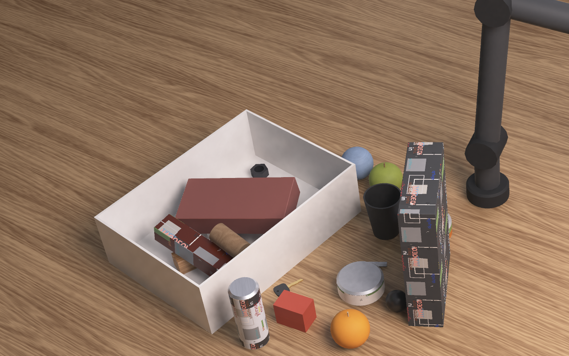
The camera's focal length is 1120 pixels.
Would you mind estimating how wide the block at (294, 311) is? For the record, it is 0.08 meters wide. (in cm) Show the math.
True size ≈ 8.0 cm (from the question)
So the width is 8.0 cm.
